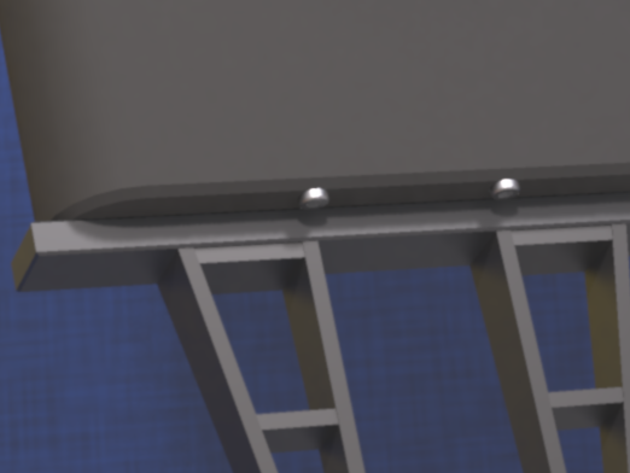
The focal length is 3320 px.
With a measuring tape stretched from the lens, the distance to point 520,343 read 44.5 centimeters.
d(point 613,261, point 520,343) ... 2 centimeters.
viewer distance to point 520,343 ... 44.5 centimeters.
